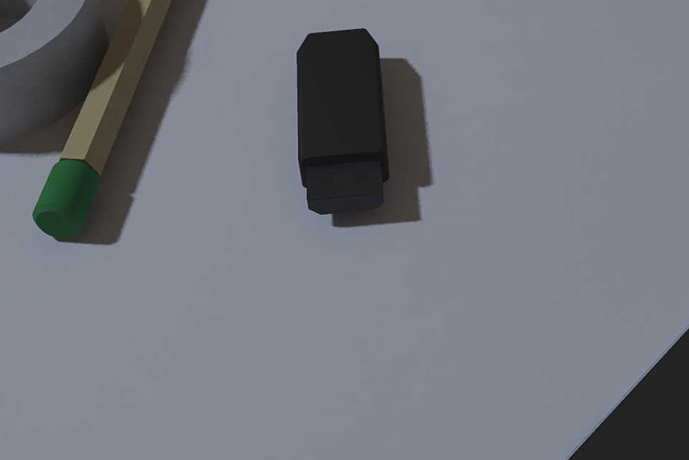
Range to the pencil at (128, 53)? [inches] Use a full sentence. Measured from the camera, the pencil at (128, 53) is 11.8 in away.
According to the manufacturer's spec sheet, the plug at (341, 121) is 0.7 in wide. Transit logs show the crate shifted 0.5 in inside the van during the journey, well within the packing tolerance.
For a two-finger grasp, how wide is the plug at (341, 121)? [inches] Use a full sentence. For the plug at (341, 121), the width is 0.7 in.
